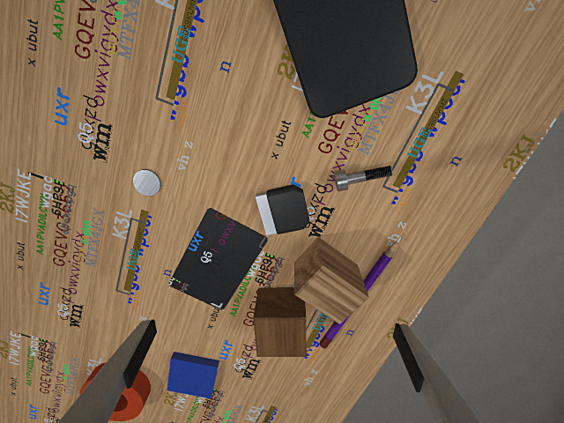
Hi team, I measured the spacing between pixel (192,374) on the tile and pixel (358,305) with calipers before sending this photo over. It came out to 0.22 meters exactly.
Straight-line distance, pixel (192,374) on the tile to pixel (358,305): 0.22 meters.
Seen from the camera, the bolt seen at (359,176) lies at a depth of 0.256 meters.
